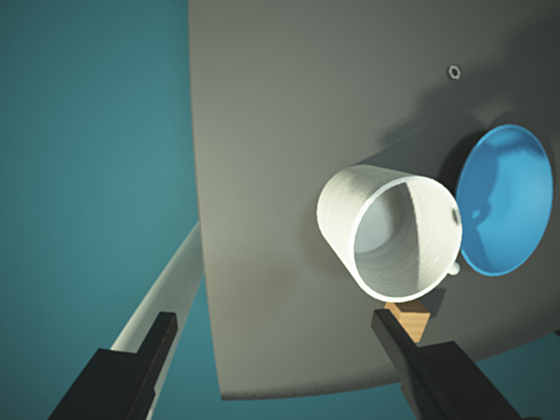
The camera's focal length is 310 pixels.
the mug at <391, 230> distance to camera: 11.5 in
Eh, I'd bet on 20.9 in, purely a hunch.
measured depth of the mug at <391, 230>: 11.5 in
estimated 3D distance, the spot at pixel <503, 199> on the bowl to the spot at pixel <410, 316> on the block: 6.8 in
